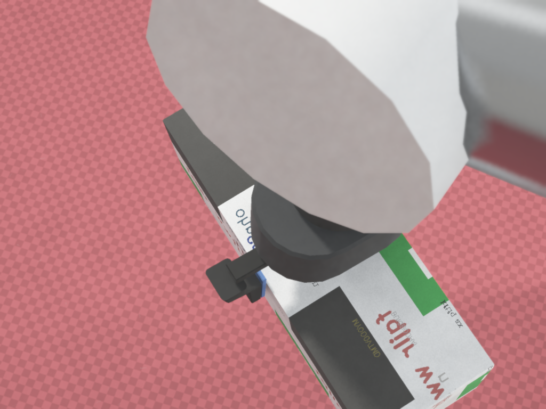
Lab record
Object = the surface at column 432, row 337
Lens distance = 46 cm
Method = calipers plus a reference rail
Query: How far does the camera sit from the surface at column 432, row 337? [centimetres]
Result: 46cm
